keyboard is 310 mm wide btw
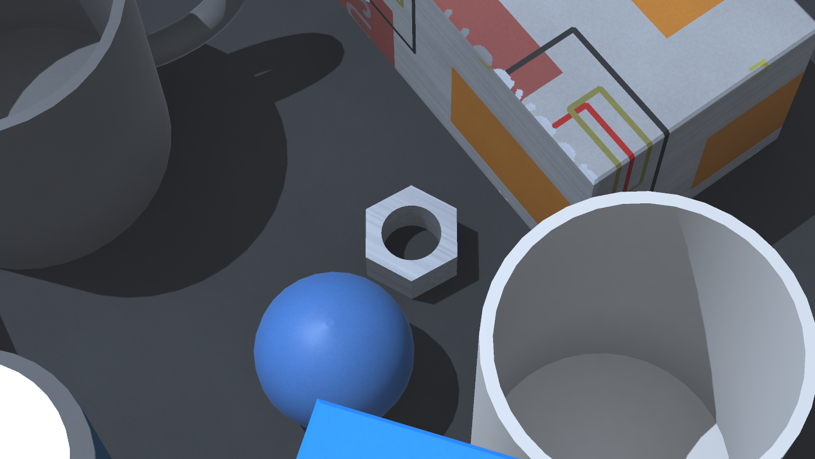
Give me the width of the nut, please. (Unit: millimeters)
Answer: Approx. 25 mm.
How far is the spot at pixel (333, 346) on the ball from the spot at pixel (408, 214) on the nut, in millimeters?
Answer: Approx. 66 mm.
